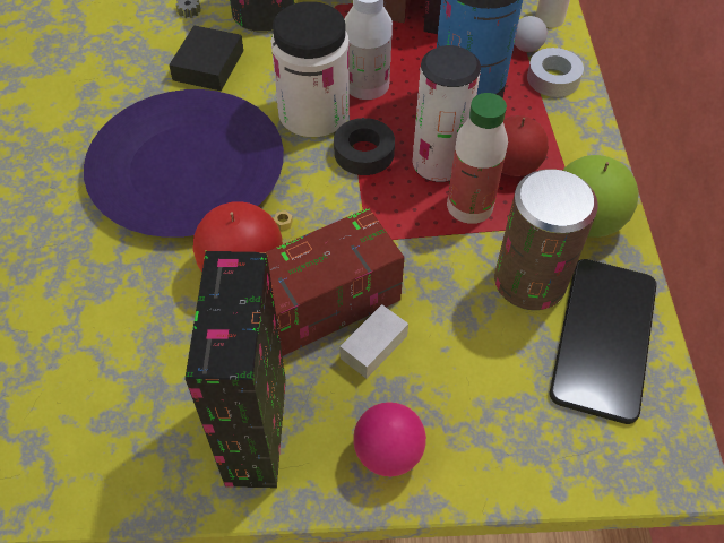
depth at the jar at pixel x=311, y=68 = 30 inches
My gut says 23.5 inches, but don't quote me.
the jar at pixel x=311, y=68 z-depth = 30 inches
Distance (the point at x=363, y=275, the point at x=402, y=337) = 2.9 inches
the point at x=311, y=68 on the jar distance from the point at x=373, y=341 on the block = 10.5 inches
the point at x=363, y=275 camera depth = 26.2 inches
